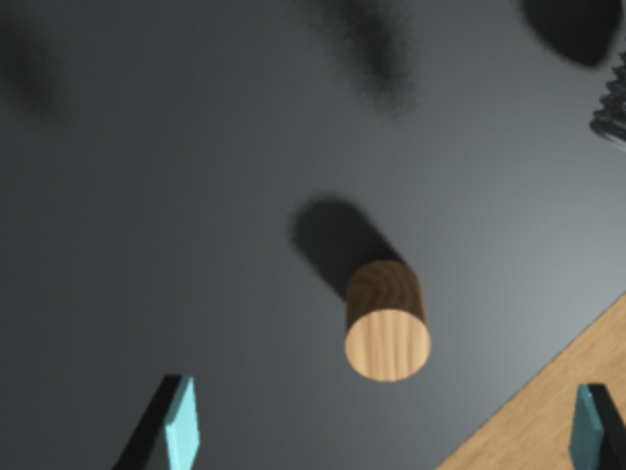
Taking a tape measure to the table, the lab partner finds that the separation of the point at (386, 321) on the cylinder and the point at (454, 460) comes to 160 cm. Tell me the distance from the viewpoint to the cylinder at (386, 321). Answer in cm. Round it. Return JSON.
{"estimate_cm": 25}
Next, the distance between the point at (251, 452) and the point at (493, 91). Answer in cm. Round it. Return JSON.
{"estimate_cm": 18}
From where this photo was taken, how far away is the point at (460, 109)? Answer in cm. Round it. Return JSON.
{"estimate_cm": 25}
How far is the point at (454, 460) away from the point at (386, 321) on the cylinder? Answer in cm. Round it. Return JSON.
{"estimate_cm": 160}
